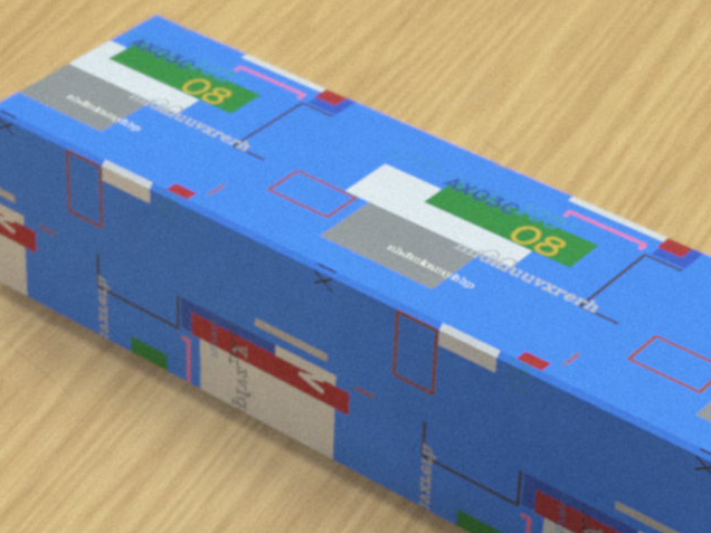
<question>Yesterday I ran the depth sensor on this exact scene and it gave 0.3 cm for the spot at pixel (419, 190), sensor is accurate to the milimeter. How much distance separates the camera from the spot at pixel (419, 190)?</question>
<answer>I think there's been a mix-up: it looks like 39.3 cm, not 0.3 cm.</answer>
